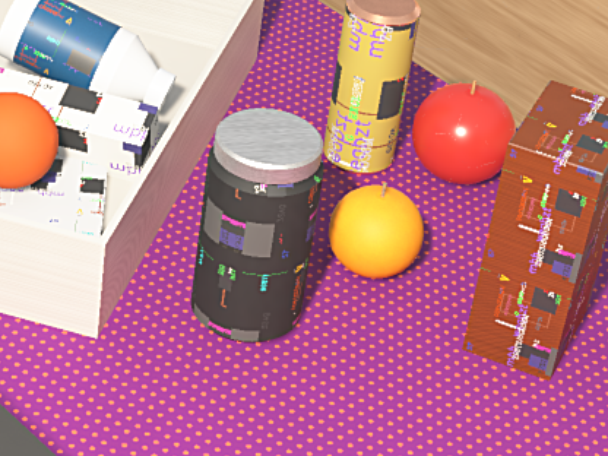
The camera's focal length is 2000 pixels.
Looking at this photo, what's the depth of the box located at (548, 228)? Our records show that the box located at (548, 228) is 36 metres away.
About 1.24 metres, going by the photo. Is 36 metres a typo?
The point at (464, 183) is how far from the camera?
It's roughly 1.46 metres from the lens.
